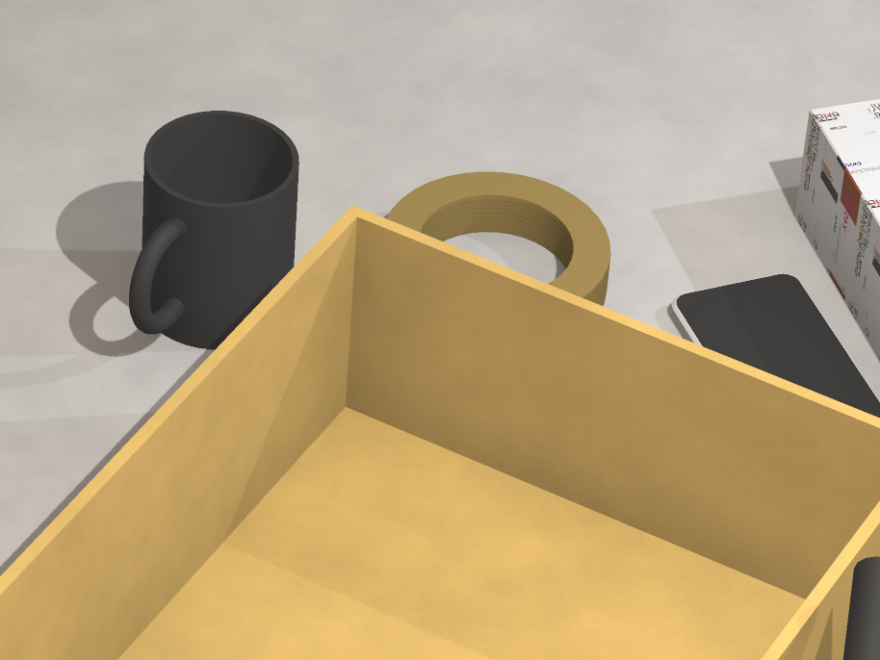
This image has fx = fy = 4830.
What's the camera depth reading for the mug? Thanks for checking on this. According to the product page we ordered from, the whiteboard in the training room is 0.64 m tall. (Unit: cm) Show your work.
True size: about 7.3 cm
Opposite edges: (142, 221), (295, 238)
Size in the image = sqrt((295 - 142)^2 + (238 - 221)^2) = 154 px
Depth = focal length * true size / size in the image = 4830 * 7.3 / 154 = 229.0 cm
